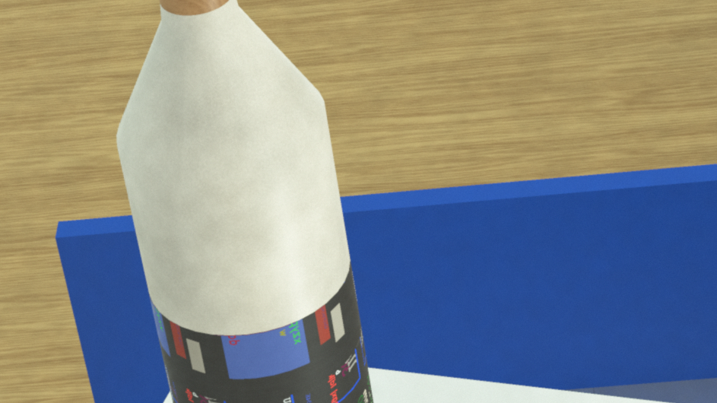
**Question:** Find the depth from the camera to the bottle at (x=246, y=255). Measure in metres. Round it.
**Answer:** 1.16

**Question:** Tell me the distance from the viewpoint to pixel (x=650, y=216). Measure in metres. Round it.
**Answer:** 2.01

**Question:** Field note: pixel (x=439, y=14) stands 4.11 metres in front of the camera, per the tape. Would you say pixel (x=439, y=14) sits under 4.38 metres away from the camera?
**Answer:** Yes

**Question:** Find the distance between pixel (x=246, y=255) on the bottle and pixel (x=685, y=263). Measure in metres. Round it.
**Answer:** 0.92

